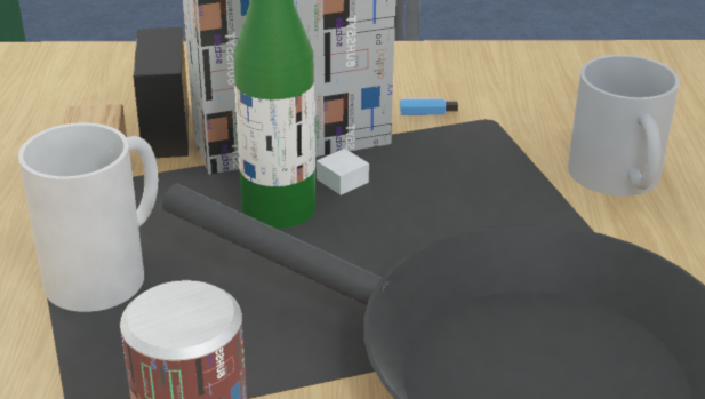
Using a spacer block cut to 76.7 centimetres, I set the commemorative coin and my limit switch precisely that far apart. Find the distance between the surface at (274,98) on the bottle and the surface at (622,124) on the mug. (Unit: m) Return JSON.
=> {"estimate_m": 0.28}
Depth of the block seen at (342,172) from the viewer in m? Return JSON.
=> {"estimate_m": 0.923}
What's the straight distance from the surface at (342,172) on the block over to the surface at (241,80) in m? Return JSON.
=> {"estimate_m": 0.138}
